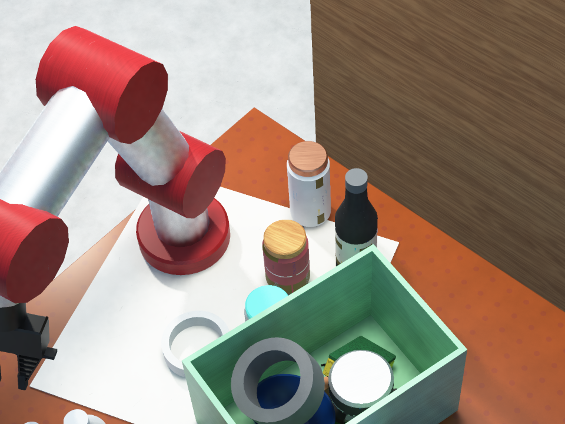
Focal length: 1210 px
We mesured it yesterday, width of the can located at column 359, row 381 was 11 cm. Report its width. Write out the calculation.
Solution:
Physical size = 11.0 cm (given)
No estimate is needed, so the answer is 11.0 cm.
